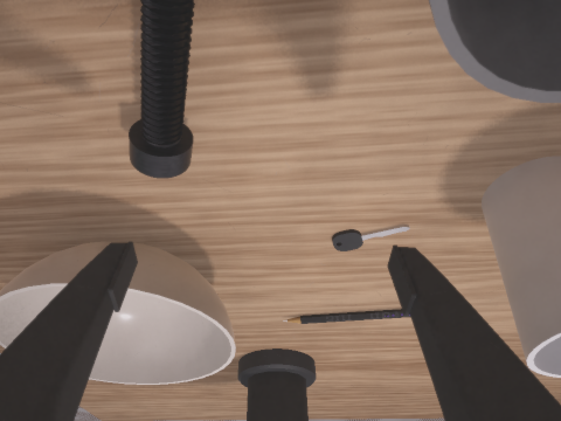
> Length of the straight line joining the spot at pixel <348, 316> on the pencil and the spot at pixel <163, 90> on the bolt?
10.6 in.
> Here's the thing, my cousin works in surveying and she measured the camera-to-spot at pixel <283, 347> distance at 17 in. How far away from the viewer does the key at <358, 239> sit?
11 in.
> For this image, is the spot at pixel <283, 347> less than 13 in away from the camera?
Nope.
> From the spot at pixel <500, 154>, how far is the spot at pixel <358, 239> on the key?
4 in.
